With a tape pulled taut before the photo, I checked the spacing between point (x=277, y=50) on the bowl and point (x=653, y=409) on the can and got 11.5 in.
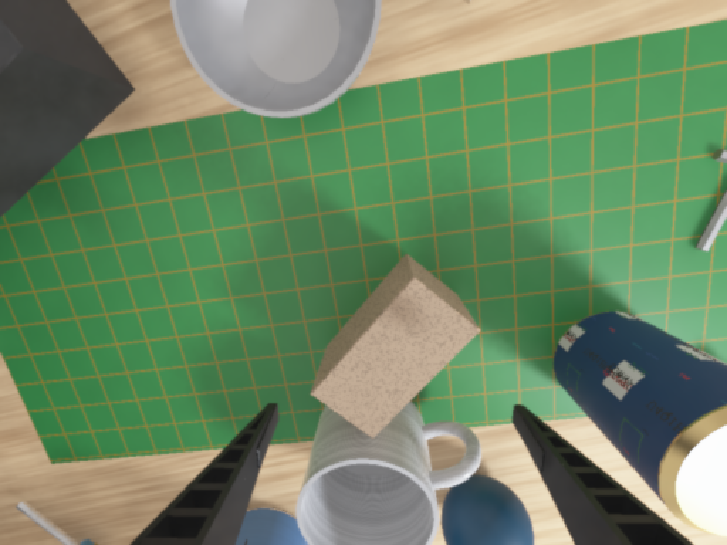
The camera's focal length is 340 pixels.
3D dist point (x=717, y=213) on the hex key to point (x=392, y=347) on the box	9.2 in
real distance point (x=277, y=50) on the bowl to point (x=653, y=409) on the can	11.5 in
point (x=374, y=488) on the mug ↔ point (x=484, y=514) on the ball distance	3.5 in
